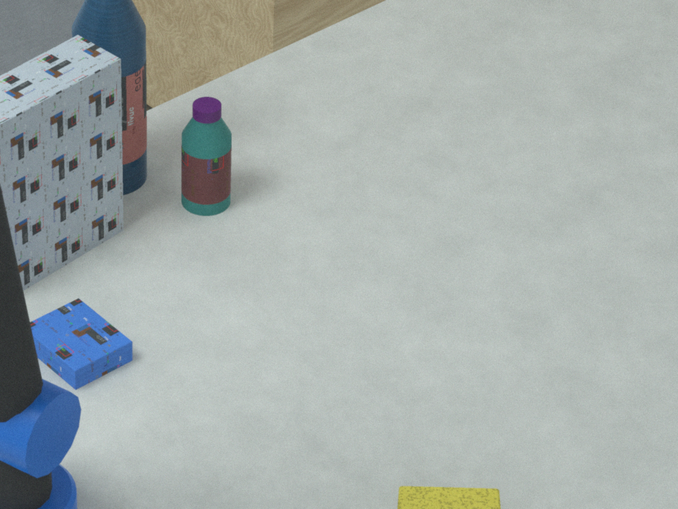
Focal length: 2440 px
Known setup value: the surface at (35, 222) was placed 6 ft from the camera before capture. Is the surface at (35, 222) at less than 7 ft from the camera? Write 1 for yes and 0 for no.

1

